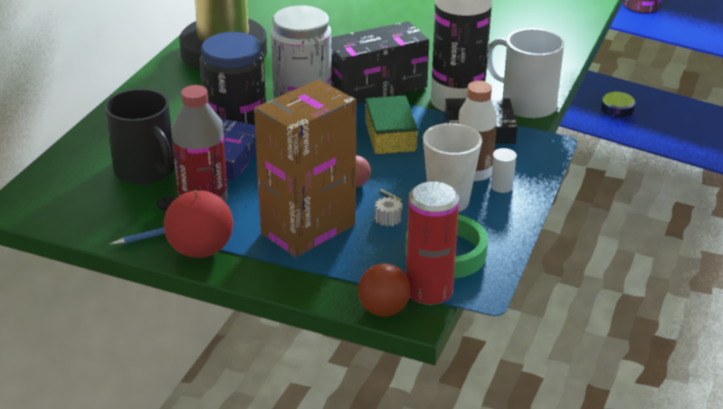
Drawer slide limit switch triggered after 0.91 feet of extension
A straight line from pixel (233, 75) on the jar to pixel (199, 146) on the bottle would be 0.6 feet long.
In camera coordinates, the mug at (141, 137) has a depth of 4.8 feet.
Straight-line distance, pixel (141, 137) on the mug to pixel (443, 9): 1.4 feet.
